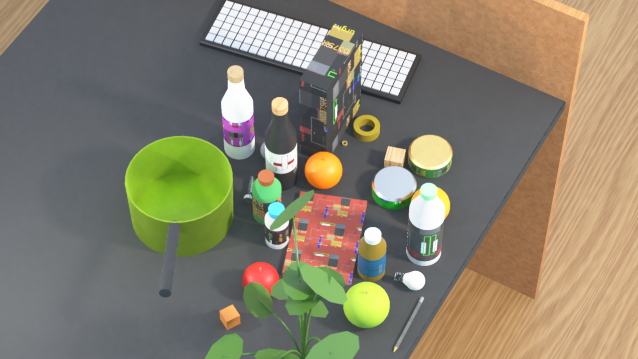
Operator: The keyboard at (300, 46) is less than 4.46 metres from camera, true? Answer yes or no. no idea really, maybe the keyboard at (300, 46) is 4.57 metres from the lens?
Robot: Yes.
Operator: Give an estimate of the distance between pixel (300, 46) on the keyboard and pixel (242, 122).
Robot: Approximately 0.31 metres.
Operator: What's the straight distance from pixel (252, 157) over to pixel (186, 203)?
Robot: Approximately 0.17 metres.
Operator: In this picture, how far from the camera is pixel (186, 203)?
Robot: Approximately 3.42 metres.
